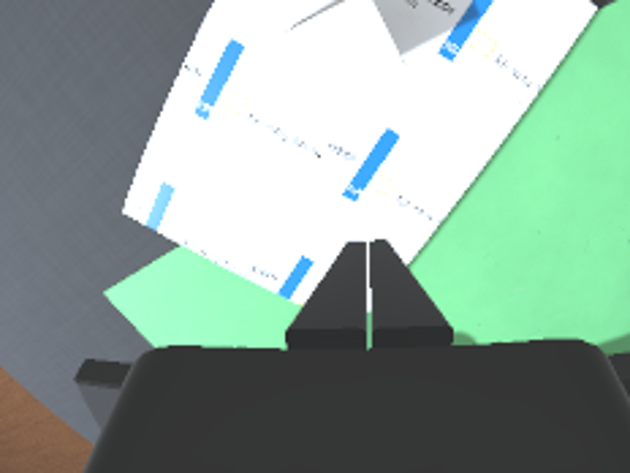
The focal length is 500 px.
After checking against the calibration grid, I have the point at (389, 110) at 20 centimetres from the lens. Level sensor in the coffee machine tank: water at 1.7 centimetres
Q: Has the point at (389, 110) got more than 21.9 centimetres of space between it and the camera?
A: no
